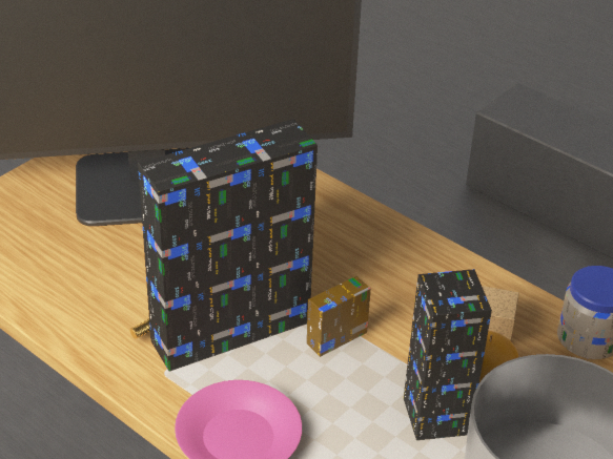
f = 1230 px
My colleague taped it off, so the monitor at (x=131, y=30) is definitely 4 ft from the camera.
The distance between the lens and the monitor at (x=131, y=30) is 4 ft.
